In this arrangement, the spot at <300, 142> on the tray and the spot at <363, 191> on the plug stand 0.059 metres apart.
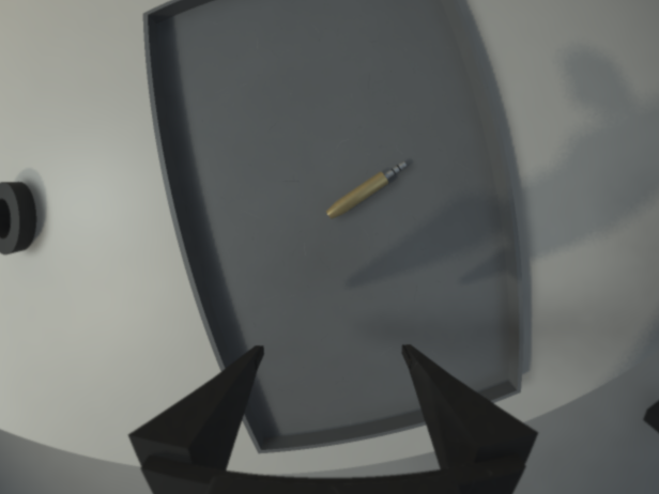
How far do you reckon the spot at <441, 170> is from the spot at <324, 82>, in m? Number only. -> 0.11
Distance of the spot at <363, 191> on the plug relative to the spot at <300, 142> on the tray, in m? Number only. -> 0.059
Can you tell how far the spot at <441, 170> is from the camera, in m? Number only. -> 0.227
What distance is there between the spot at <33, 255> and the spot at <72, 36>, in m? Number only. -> 0.239
